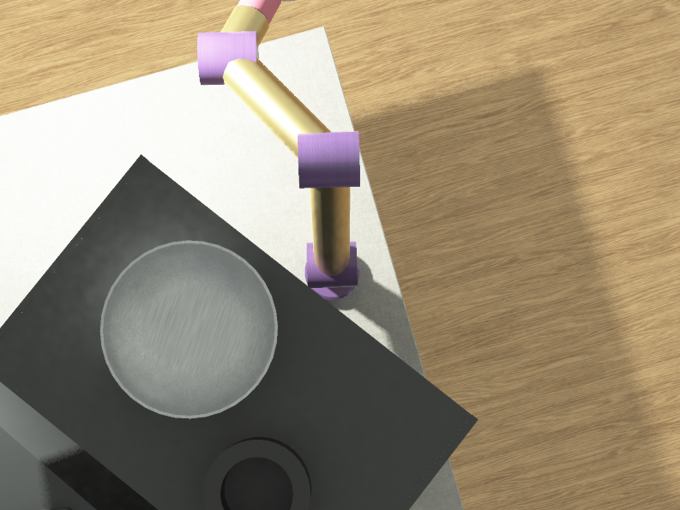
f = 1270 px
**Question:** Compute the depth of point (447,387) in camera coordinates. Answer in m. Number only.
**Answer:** 2.87

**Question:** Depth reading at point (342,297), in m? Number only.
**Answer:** 2.08

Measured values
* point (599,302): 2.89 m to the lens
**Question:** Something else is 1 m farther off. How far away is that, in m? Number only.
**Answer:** 3.89

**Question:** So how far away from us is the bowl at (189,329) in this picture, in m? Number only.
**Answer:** 1.39

